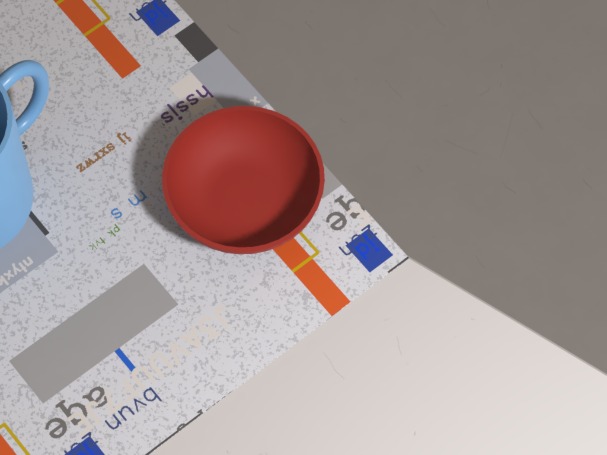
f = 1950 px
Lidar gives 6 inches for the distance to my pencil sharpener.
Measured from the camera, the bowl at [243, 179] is 49.5 inches away.
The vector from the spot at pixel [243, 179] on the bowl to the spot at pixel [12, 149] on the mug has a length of 6.3 inches.
